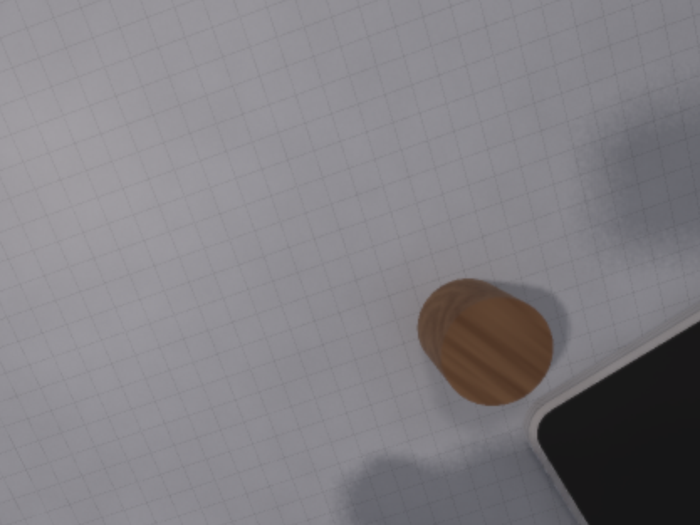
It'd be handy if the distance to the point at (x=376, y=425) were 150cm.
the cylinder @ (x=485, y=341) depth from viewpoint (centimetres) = 16.8
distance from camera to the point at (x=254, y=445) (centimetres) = 19.8
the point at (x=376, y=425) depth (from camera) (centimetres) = 20.1
